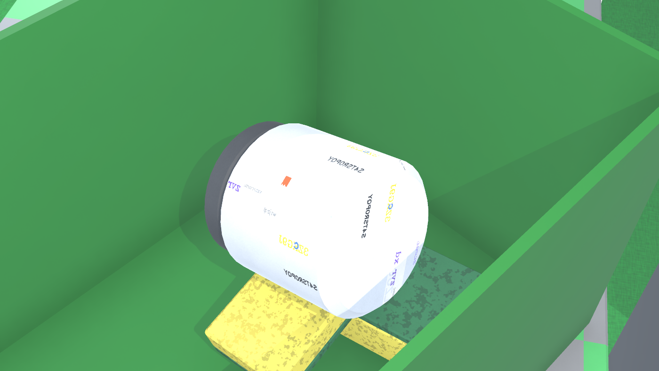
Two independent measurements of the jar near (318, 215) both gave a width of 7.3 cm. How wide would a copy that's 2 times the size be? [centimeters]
14.6 cm

